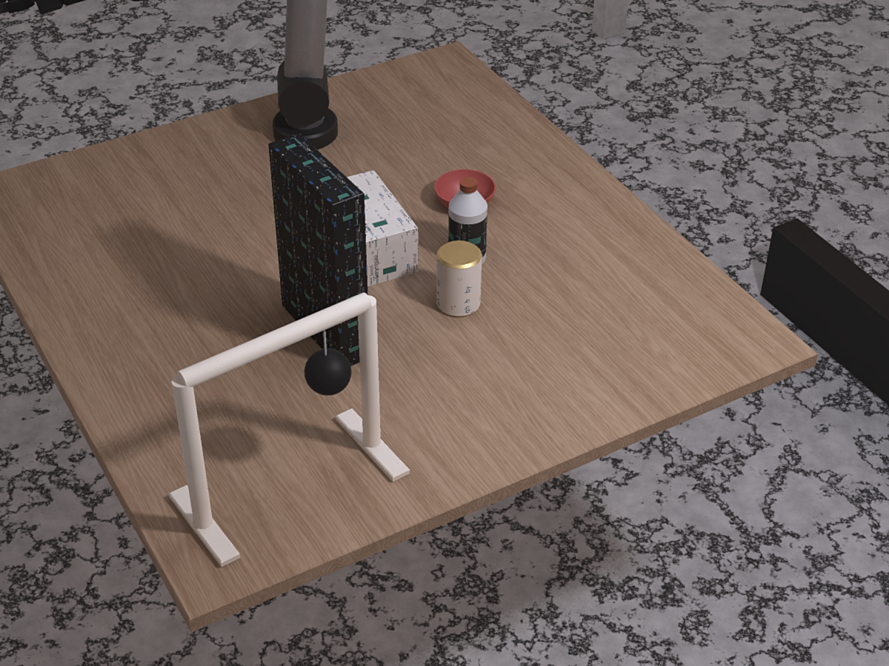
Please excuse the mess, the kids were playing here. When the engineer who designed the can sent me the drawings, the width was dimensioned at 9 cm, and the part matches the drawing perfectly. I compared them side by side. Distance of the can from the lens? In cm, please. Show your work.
Actual size: about 9.0 cm (your figure)
Edges: (436, 278), (480, 278)
Size in the image = 480 - 436 = 44 px
Focal length: about 1460 px
Distance = focal length * actual size / size in the image = 1460 * 9.0 / 44 = 298.6 cm
